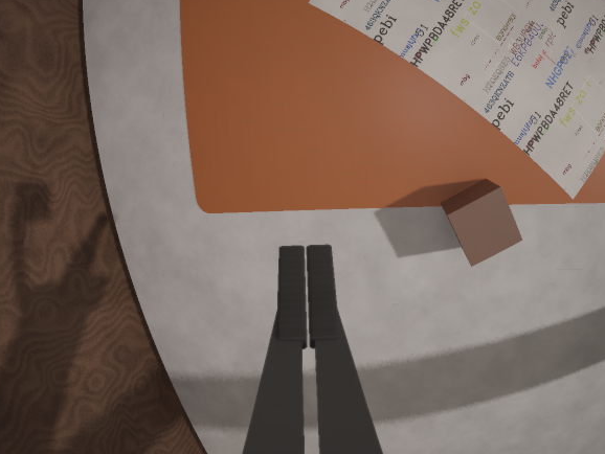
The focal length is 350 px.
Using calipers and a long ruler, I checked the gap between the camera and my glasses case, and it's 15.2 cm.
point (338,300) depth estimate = 33.2 cm
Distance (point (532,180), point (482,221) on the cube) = 7.9 cm
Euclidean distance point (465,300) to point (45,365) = 45.3 cm
